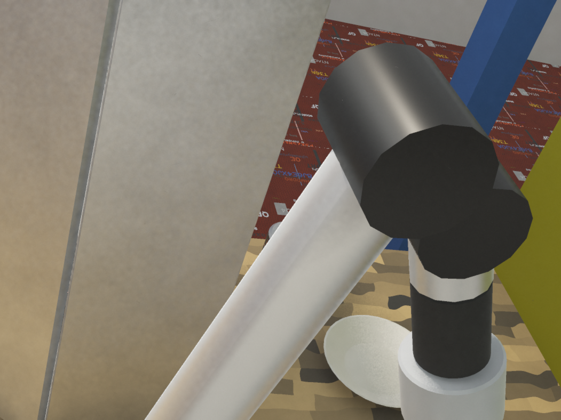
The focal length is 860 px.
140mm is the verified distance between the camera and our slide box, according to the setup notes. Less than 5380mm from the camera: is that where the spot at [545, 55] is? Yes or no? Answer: Yes
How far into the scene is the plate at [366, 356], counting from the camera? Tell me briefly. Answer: Depth: 1227mm.
